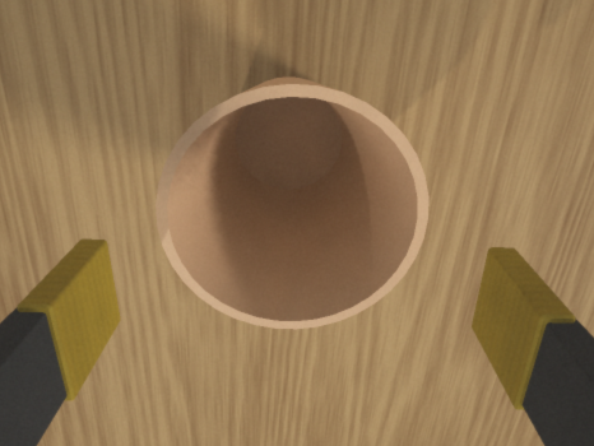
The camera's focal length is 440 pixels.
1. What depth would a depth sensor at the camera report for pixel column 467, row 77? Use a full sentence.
The scene depth at pixel column 467, row 77 is 18.3 centimetres.
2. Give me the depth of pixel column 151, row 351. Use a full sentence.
The distance between the lens and pixel column 151, row 351 is 24.5 centimetres.
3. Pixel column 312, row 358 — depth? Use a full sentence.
The camera is separated from pixel column 312, row 358 by 25.1 centimetres.
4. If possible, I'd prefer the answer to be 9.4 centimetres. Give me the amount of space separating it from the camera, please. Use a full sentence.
Pixel column 312, row 358 sits 25.1 centimetres from the camera.
